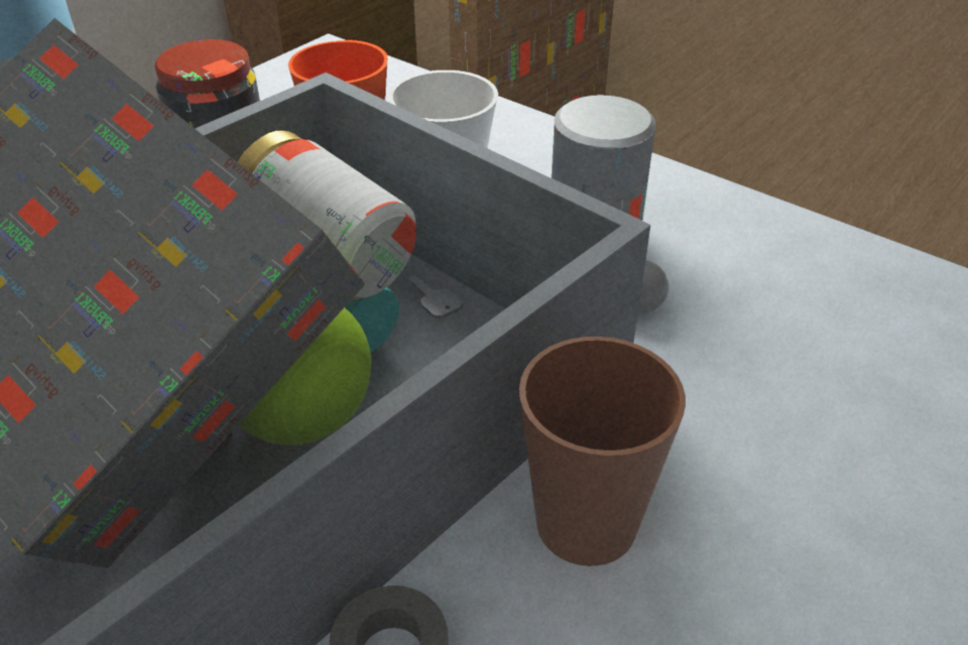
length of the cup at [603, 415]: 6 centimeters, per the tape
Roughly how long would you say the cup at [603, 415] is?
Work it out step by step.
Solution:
True span = 6.0 cm (as stated)
Answer: 6.0 cm
